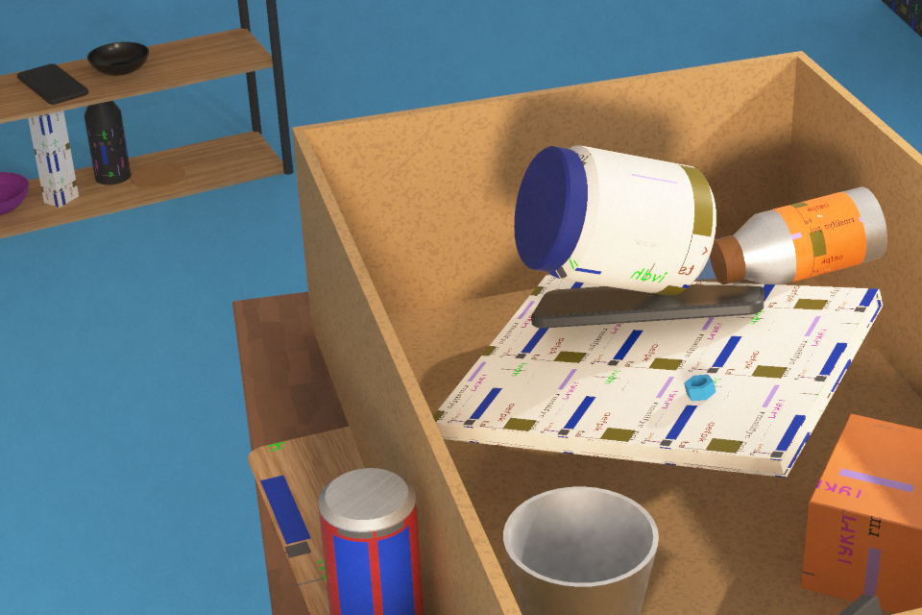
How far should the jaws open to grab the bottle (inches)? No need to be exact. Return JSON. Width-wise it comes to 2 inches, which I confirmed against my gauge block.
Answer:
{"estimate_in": 2}
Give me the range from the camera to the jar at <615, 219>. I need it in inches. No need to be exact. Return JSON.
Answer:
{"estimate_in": 44}
